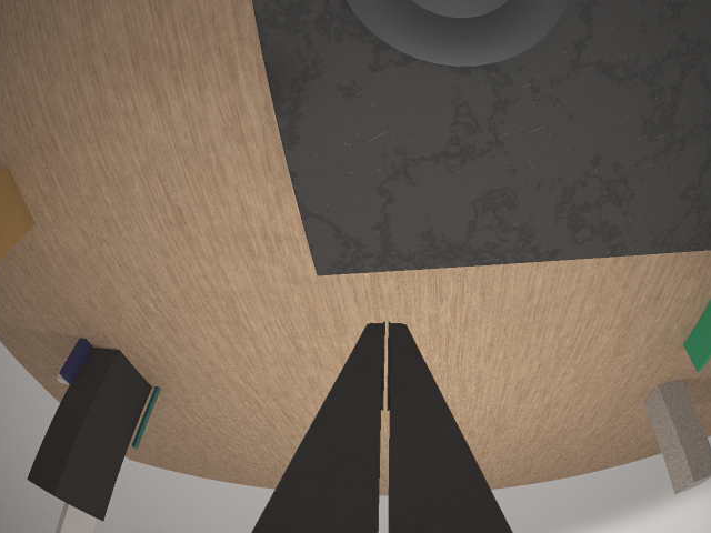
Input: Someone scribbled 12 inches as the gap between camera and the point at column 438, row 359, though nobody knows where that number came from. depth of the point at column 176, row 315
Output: 73.2 inches
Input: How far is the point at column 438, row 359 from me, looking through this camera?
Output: 73.8 inches
